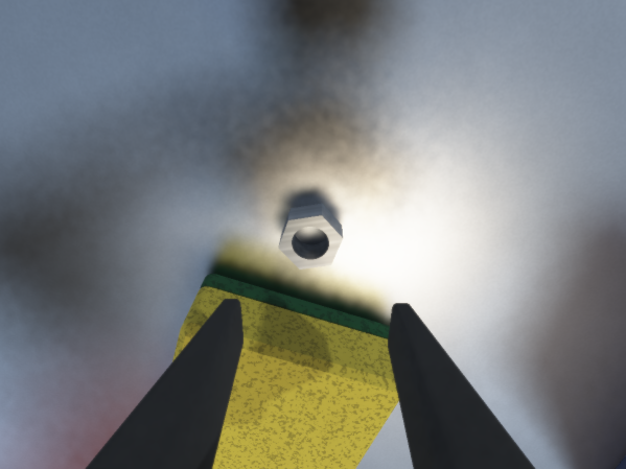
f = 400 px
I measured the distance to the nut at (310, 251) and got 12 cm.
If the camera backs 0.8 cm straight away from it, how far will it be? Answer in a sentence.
That would be 12.8 cm.

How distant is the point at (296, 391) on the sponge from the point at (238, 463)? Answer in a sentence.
Going straight from the point at (296, 391) on the sponge to the point at (238, 463) covers 3.9 cm.

